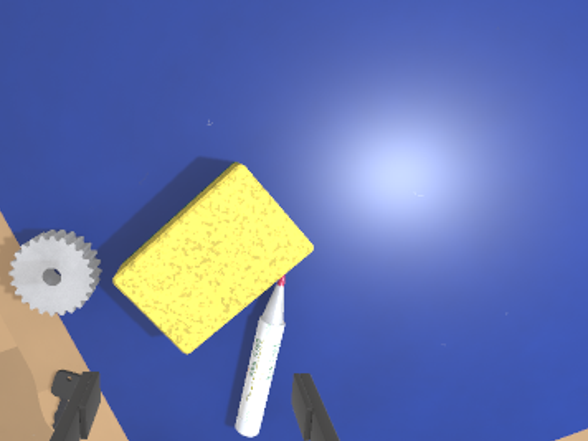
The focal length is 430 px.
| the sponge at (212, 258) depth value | 26.2 cm |
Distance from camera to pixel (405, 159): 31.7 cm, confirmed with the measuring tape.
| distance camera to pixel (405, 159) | 31.7 cm |
